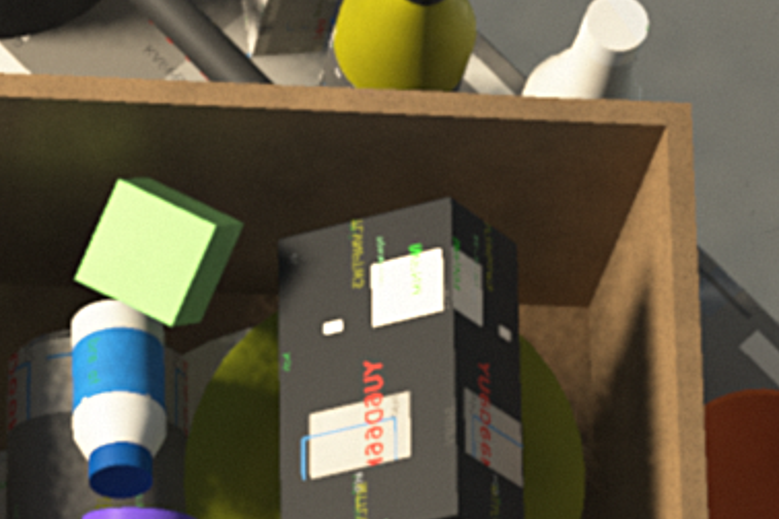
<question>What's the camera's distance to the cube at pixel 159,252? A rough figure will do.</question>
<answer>About 286 centimeters</answer>
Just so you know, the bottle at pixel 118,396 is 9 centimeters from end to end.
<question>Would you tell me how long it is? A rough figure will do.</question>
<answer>9 centimeters</answer>
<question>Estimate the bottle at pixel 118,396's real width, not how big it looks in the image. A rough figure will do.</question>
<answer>About 4 centimeters</answer>
